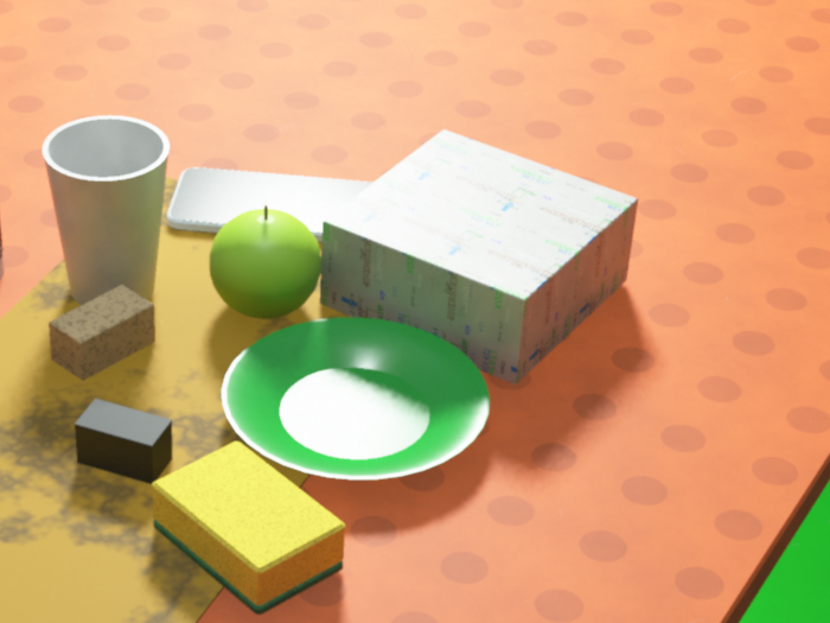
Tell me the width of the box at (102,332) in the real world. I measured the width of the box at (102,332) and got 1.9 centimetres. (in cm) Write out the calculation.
Actual span = 1.9 cm (your figure)
So the width is 1.9 cm.
